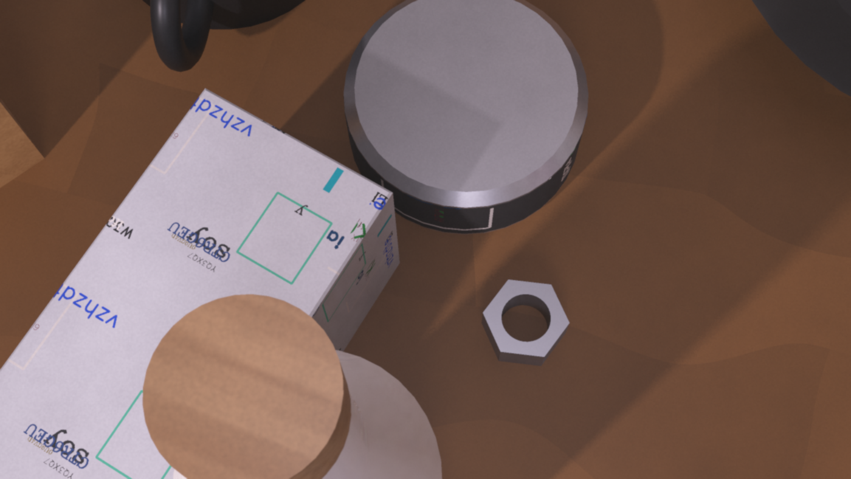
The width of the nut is 1.1 in.
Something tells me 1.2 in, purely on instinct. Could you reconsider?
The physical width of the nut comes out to 1.1 in.
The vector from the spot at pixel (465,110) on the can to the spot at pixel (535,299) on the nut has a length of 2.7 in.
